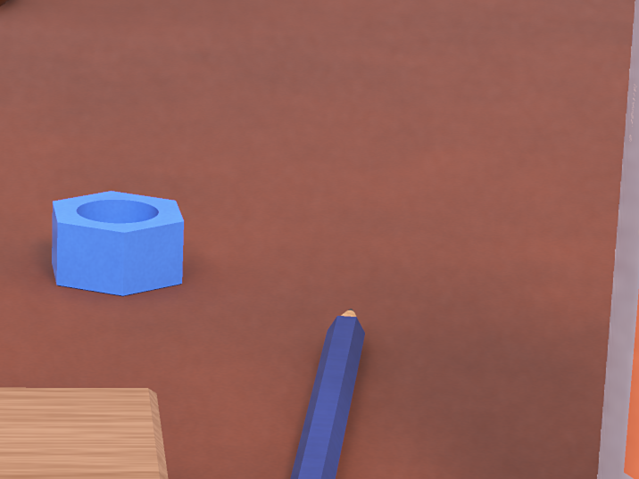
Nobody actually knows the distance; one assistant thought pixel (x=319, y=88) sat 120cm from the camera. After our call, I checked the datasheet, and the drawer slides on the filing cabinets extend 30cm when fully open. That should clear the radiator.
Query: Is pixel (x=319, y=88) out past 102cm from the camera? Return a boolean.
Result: false
